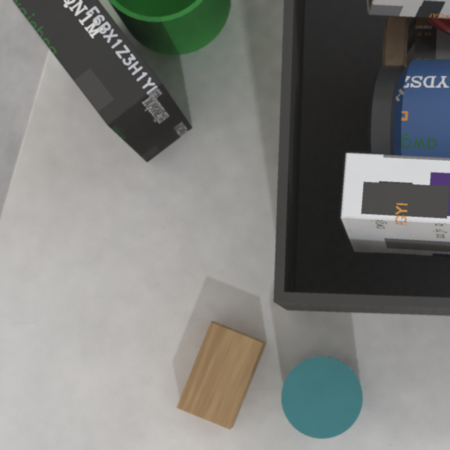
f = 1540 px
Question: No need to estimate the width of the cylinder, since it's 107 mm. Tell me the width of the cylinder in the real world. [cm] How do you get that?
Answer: Physical span ≈ 10.7 cm (your figure)
So the width is 10.7 cm.
